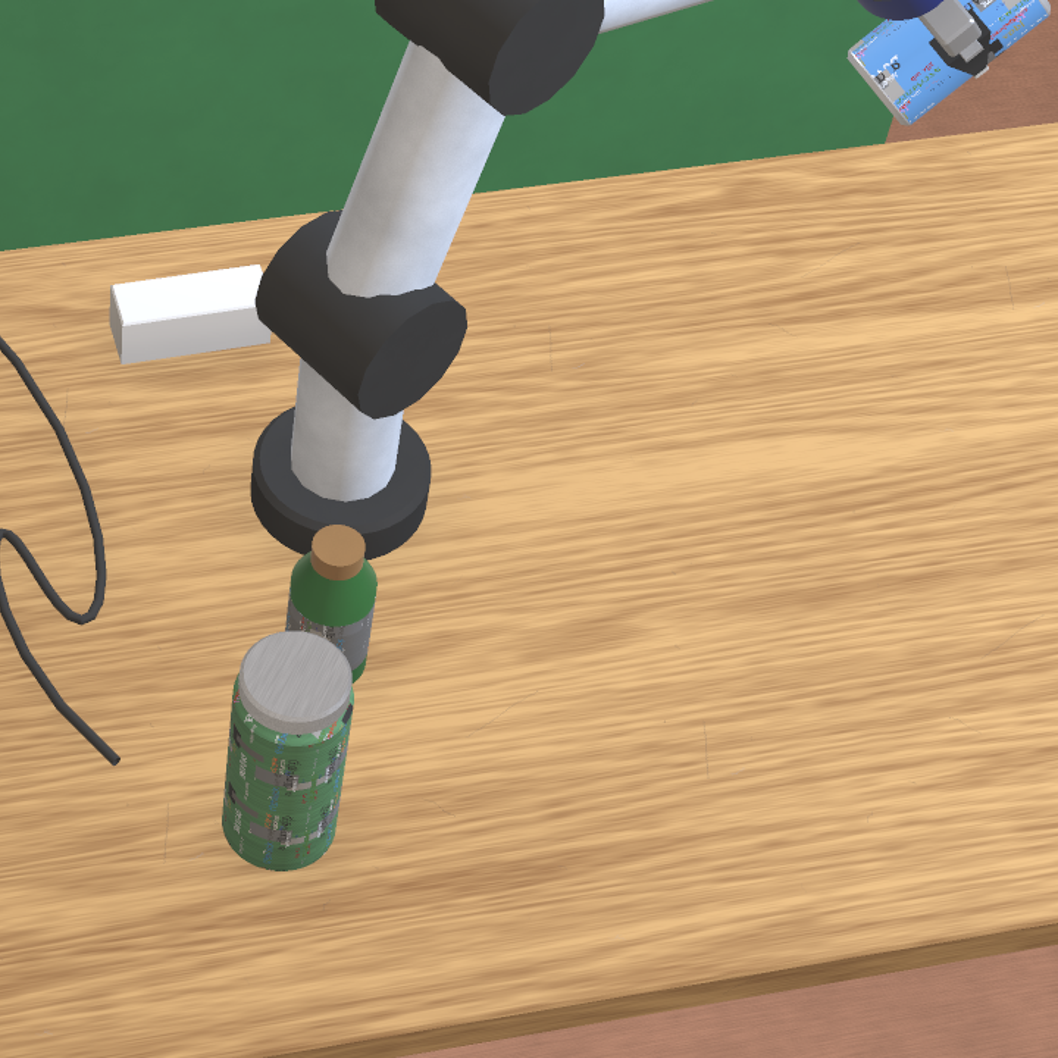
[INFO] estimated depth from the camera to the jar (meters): 1.47
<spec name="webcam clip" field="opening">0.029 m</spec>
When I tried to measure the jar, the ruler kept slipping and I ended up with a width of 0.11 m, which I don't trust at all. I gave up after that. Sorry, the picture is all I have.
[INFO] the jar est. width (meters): 0.06
